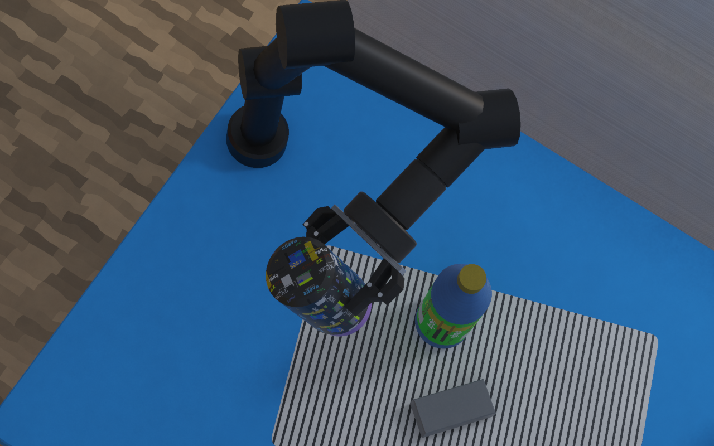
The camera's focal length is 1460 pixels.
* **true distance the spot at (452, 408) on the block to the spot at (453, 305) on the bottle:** 0.5 ft
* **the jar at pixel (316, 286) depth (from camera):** 4.4 ft
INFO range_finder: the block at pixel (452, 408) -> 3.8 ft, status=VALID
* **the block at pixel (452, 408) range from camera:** 3.8 ft
